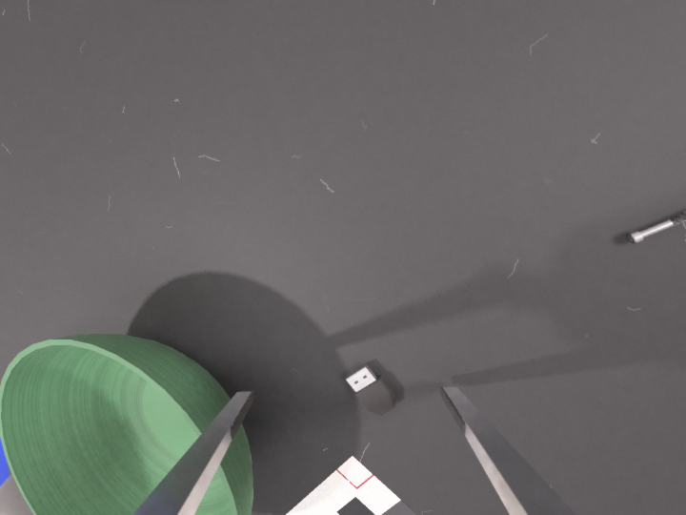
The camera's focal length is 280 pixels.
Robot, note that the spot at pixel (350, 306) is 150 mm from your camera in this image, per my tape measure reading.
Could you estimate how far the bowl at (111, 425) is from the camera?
203 mm
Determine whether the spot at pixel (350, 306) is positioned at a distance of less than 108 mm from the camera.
No
